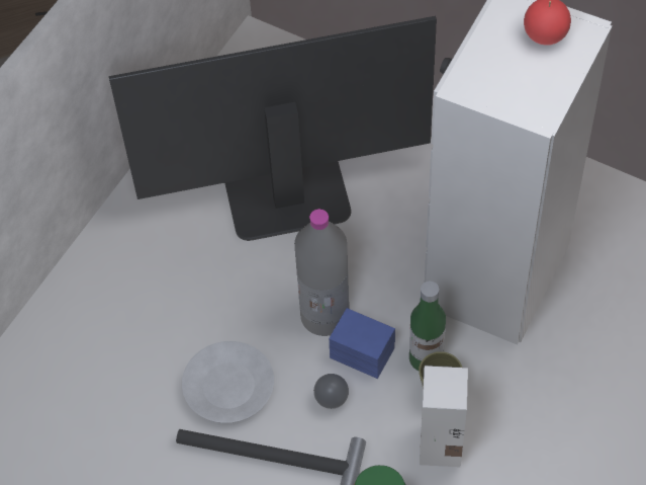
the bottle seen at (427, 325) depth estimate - 2.53 meters
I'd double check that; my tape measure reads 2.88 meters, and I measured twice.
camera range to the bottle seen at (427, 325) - 2.88 meters
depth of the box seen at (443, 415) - 2.74 meters
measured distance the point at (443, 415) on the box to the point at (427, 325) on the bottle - 0.22 meters
